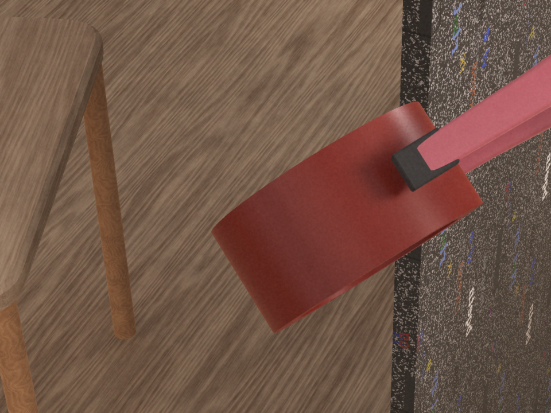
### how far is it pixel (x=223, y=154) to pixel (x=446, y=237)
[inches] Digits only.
42.5

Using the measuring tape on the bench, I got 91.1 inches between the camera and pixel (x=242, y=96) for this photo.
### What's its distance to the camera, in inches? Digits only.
91.1

